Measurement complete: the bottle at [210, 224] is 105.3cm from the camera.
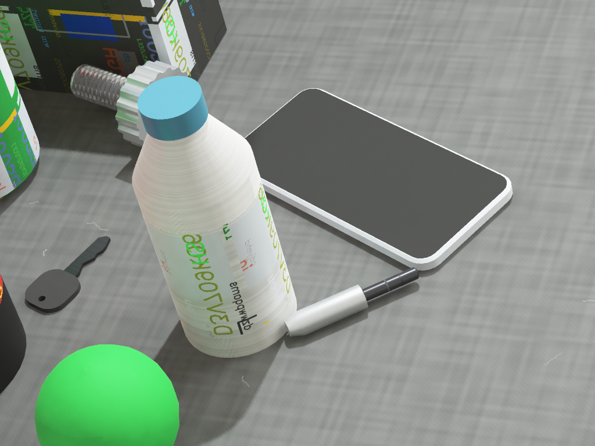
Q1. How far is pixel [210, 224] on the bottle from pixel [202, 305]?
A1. 6.2cm

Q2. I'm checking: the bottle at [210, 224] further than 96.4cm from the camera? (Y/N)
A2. Y

